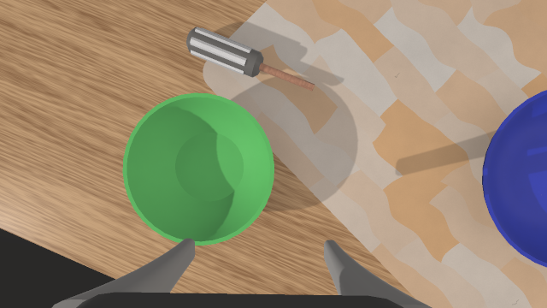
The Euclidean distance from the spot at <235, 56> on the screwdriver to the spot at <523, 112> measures 22.7 cm.
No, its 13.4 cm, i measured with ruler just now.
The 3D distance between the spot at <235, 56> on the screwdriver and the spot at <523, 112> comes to 13.4 cm.
